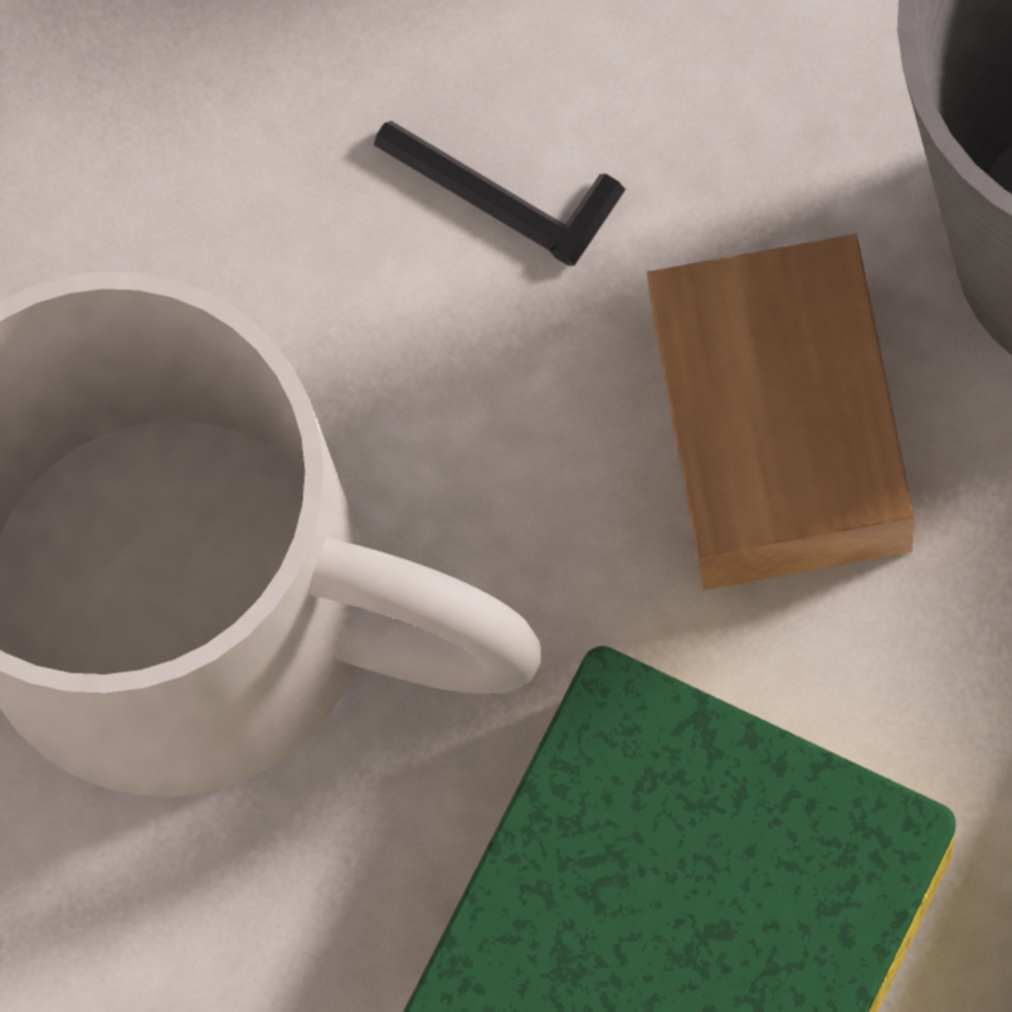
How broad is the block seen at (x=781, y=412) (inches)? roughly 1.5 in
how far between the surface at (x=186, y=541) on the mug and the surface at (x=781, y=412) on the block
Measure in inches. roughly 4.3 in
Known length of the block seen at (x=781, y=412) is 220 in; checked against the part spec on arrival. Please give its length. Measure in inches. 220 in can't be right. It looks like about 2.3 in.
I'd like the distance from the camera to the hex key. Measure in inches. roughly 34.4 in
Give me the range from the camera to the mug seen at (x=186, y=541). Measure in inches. roughly 33.8 in
